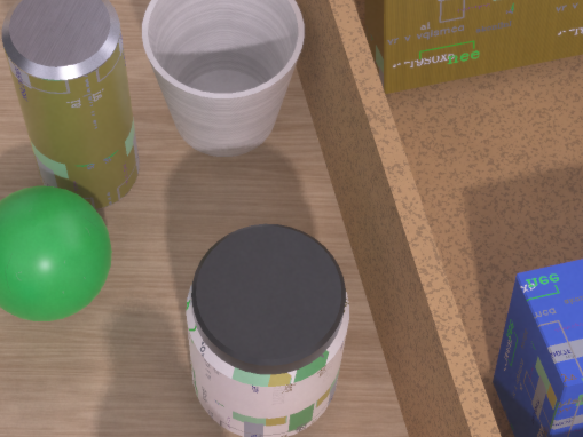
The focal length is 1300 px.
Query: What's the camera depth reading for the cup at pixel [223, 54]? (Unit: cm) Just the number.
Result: 71.5
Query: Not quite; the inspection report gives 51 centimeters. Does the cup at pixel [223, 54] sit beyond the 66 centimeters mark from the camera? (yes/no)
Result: No.
